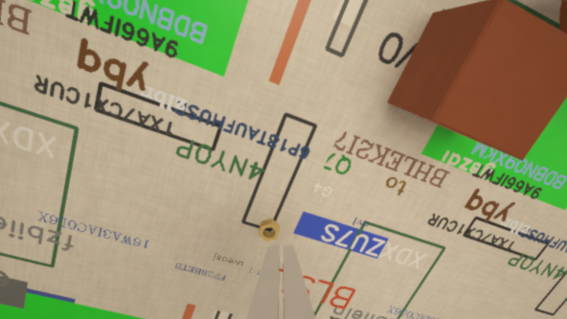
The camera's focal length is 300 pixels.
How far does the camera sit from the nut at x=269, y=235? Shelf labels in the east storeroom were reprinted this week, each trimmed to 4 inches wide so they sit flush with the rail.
The camera is separated from the nut at x=269, y=235 by 8 inches.
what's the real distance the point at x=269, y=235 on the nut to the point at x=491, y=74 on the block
A straight line from the point at x=269, y=235 on the nut to the point at x=491, y=74 on the block would be 6 inches long.
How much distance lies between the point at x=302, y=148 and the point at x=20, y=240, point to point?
Measured point to point, the point at x=302, y=148 and the point at x=20, y=240 are 8 inches apart.
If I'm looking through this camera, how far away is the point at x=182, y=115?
The point at x=182, y=115 is at a depth of 7 inches.
